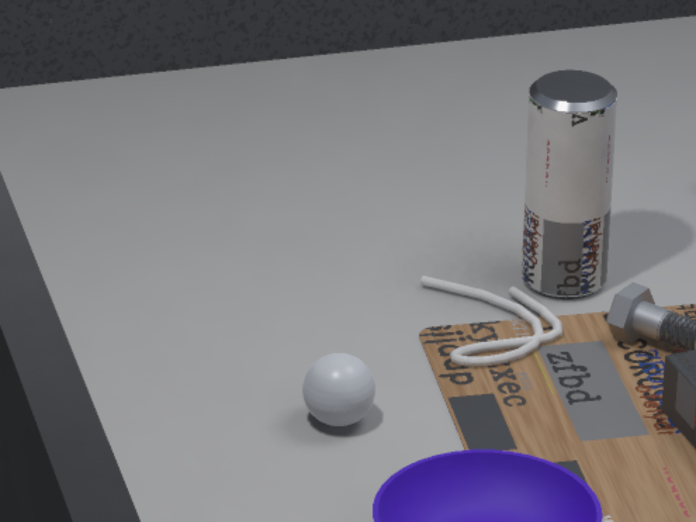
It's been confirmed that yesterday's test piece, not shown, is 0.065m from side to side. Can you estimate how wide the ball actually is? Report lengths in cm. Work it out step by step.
Distance ≈ 179.4 cm
Edge pixels: (313, 364), (363, 414)
Size in the image = √((363 − 313)² + (414 − 364)²) = 71 px
Focal length ≈ 3170 px
True size = distance × size in the image ÷ focal length = 179.4 × 71 ÷ 3170 = 4.0 cm
